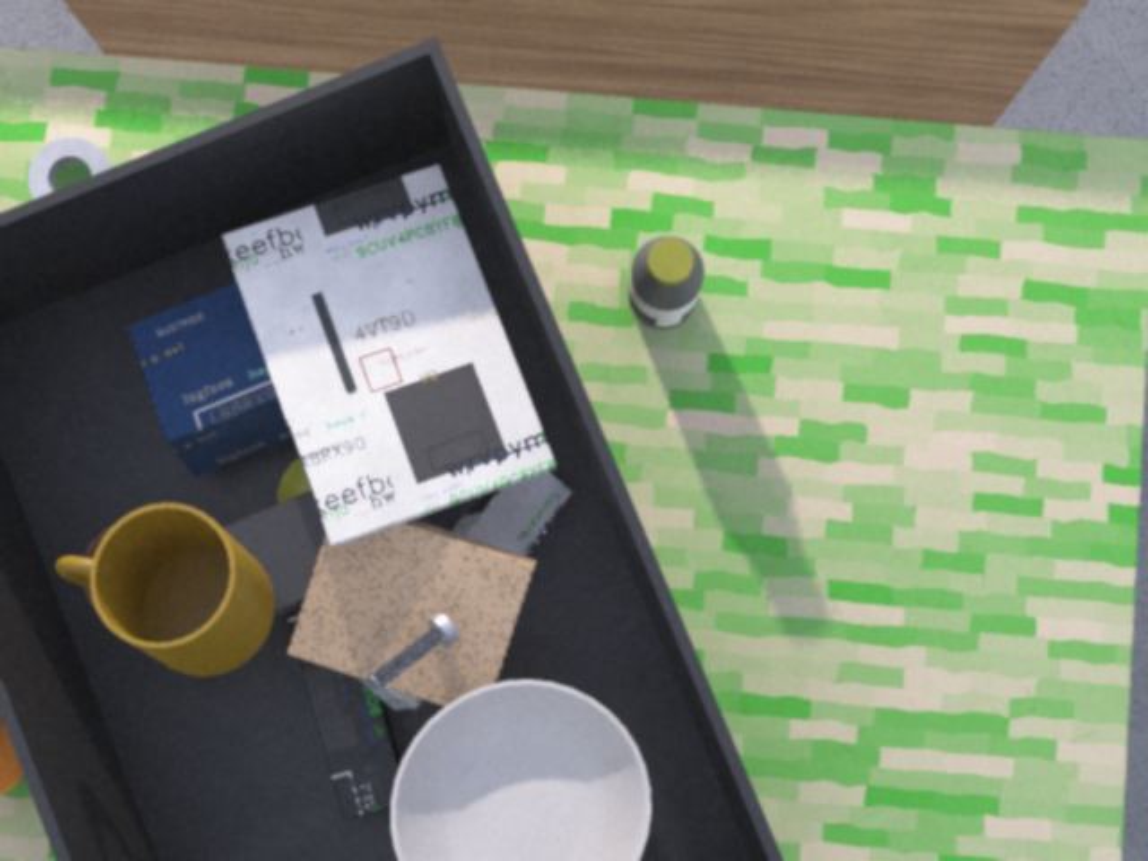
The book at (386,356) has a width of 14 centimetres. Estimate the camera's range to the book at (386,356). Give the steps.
Physical size ≈ 14.0 cm (from the question)
Edges: (276, 392), (496, 313)
Apparent size = sqrt((496 - 276)^2 + (392 - 313)^2) = 234 px
Focal length ≈ 2010 px
Distance = focal length * physical size / apparent size = 2010 * 14.0 / 234 = 120.3 cm
